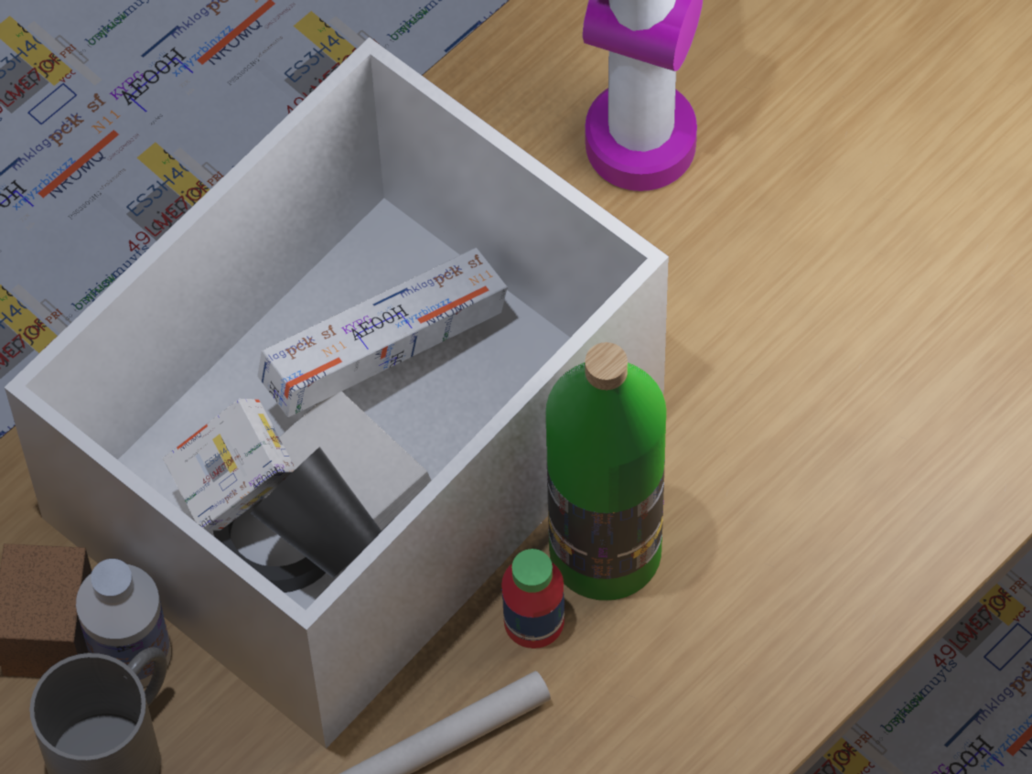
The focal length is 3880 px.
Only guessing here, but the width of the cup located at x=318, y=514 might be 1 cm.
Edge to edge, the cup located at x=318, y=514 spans 8 cm.
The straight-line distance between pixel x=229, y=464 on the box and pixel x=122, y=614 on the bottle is 15 cm.
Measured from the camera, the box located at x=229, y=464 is 295 cm away.
